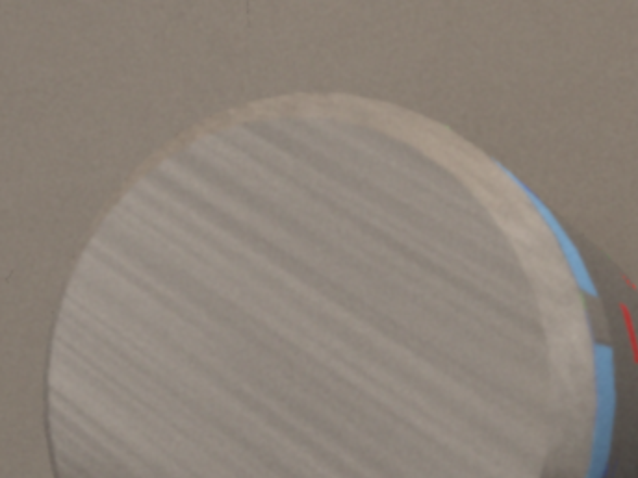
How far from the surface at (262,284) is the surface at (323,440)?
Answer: 2 cm.
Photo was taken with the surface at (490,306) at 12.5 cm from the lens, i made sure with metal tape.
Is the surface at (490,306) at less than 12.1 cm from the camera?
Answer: Nope.
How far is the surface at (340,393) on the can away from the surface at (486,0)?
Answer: 15.1 cm.
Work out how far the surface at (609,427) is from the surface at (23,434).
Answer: 20.1 cm.
